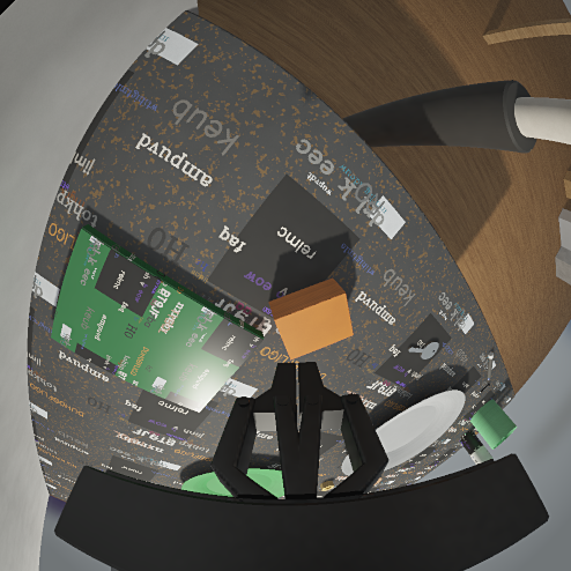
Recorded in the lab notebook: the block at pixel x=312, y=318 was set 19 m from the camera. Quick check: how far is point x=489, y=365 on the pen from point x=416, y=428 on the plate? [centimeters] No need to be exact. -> 19 centimetres.
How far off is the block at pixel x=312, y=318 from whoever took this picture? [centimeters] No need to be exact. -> That 19 m doesn't fit this picture. I'd estimate 19 centimetres.
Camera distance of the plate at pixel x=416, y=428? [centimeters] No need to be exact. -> 39 centimetres.
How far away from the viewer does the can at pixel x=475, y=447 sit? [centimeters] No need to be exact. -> 49 centimetres.
